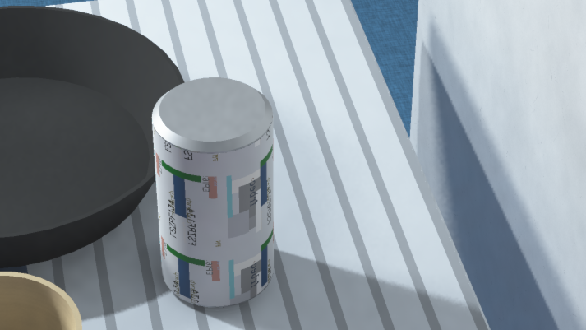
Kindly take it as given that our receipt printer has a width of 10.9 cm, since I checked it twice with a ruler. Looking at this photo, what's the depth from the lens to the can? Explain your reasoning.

Actual size ≈ 13.3 cm
Edge pixels: (211, 77), (215, 307)
Size in pixels = √((215 - 211)² + (307 - 77)²) = 230 px
Focal length ≈ 1590 px
Depth = focal length × actual size / size in pixels = 1590 × 13.3 / 230 = 91.9 cm
